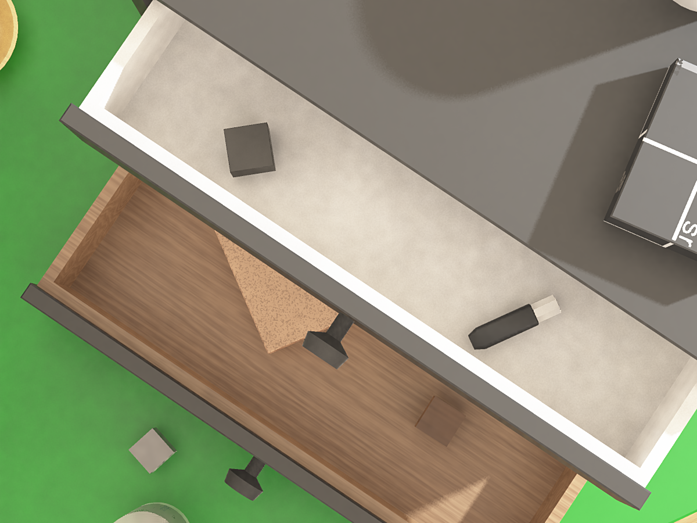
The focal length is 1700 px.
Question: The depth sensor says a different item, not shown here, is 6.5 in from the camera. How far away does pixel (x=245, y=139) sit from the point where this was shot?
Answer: 38.9 in

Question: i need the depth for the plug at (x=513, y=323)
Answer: 39.1 in

